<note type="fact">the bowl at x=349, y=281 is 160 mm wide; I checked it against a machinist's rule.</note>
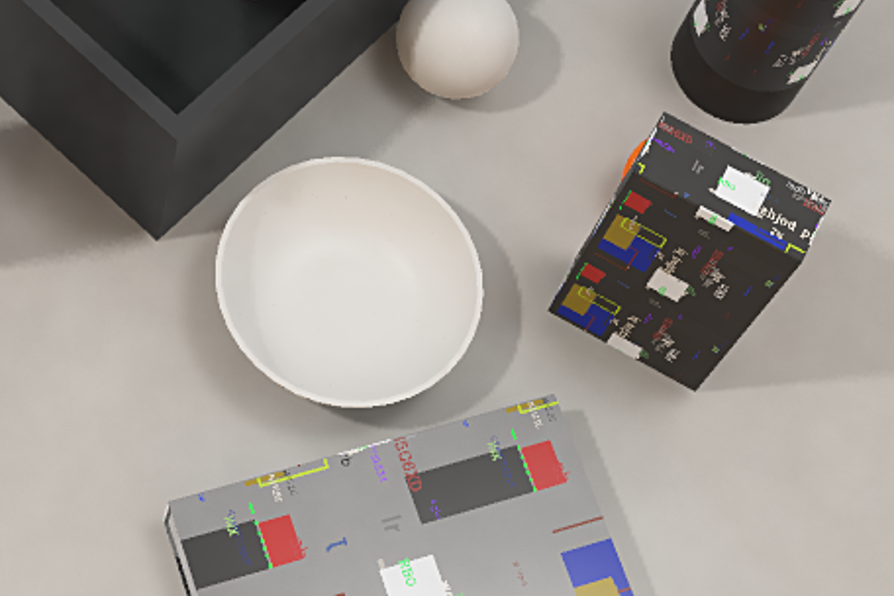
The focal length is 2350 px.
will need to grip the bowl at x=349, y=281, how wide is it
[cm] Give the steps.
True size ≈ 16.0 cm (as stated)
Answer: 16.0 cm
